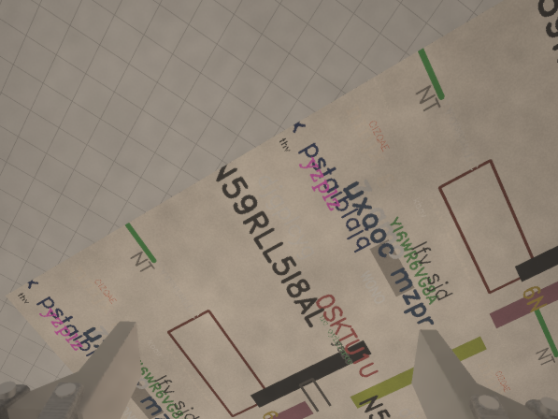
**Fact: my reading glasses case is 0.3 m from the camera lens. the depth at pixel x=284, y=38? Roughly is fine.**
0.17 m

